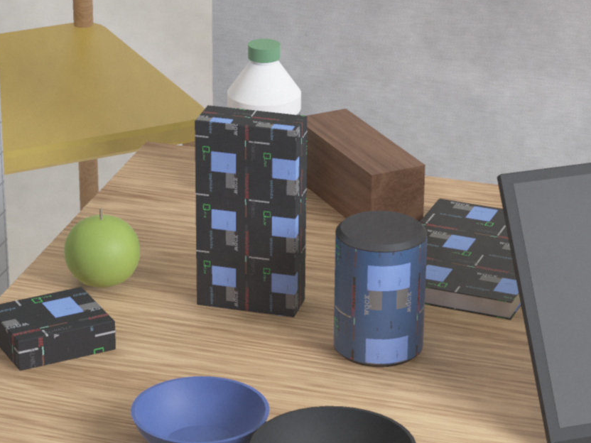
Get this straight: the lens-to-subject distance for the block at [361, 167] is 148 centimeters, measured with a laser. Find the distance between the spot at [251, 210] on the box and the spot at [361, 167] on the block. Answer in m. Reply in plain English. It comes to 0.15 metres.
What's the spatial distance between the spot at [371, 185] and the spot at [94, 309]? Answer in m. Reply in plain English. I get 0.23 metres.
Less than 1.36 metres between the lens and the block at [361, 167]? No.
